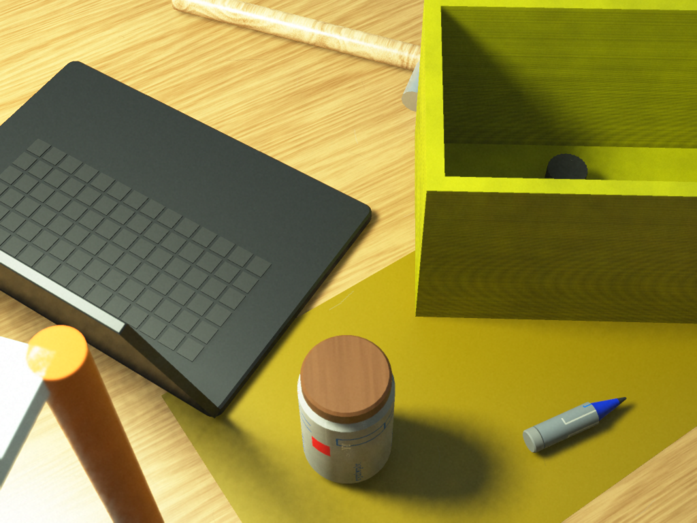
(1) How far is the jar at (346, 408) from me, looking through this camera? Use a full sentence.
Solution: The camera sees the jar at (346, 408) at a depth of 689 millimetres.
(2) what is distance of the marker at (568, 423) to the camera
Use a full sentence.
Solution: In camera coordinates, the marker at (568, 423) has a depth of 789 millimetres.
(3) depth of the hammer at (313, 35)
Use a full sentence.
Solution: The range from the camera to the hammer at (313, 35) is 1024 millimetres.
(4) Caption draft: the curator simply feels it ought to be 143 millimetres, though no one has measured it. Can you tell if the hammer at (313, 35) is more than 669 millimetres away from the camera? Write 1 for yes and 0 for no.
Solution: 1
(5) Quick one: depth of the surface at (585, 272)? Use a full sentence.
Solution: The distance from the camera to the surface at (585, 272) is 801 millimetres.
